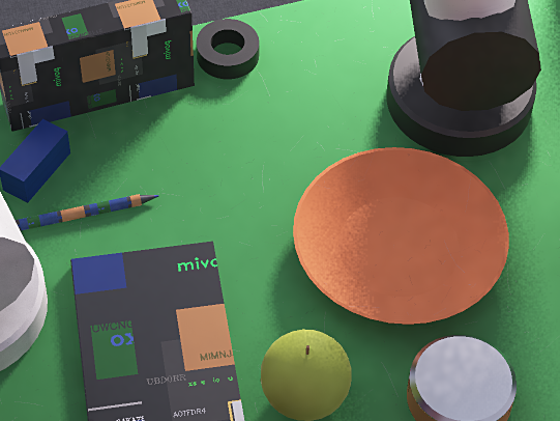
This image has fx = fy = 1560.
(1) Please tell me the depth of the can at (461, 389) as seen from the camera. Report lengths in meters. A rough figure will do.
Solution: approx. 1.2 metres
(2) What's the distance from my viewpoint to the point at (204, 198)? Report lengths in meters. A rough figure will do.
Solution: approx. 1.4 metres
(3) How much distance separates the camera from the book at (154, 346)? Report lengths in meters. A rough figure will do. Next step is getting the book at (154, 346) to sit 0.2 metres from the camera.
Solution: approx. 1.3 metres
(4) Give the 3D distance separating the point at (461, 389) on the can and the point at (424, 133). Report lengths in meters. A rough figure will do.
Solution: approx. 0.3 metres
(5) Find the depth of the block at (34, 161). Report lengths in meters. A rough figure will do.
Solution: approx. 1.4 metres
